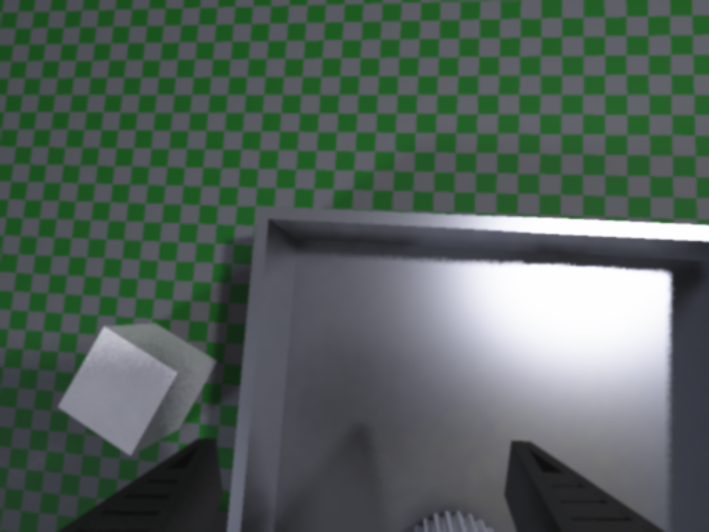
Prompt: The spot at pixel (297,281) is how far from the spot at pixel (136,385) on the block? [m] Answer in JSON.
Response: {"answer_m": 0.08}

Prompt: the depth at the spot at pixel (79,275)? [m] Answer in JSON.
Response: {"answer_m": 0.21}

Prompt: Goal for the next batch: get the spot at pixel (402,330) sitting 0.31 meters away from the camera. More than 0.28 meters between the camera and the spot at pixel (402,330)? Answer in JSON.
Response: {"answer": false}

